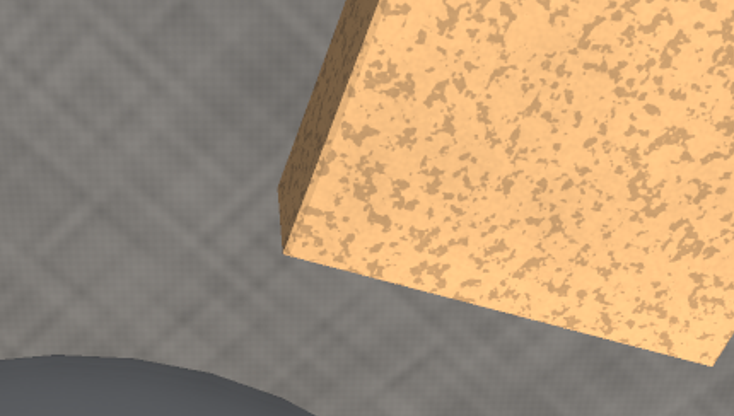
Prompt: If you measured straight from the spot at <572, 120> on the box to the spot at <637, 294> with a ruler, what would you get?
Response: 30 millimetres

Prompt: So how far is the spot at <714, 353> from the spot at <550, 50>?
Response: 56 millimetres

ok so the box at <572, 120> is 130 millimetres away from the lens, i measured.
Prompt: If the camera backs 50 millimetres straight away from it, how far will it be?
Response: 180 millimetres

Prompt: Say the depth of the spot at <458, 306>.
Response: 168 millimetres

